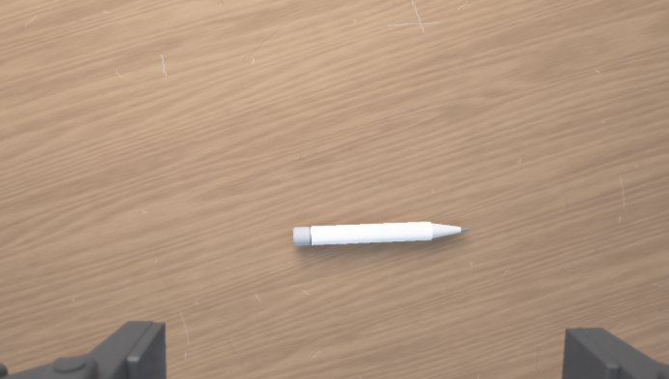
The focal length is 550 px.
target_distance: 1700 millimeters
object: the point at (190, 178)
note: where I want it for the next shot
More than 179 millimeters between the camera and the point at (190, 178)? yes
